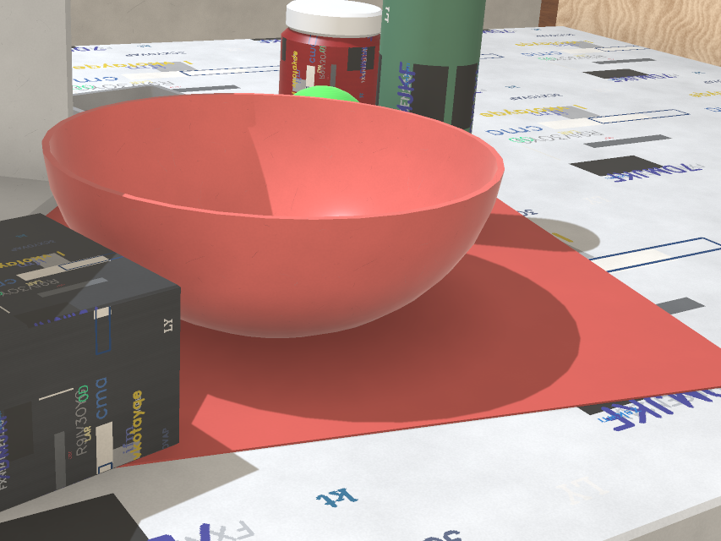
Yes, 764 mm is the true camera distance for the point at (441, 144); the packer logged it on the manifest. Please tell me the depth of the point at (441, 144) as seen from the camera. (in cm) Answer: 76.4 cm
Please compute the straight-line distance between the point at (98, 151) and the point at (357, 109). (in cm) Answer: approximately 18.4 cm
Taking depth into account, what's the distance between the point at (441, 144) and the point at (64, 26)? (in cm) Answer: approximately 29.7 cm
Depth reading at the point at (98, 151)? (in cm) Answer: approximately 73.6 cm
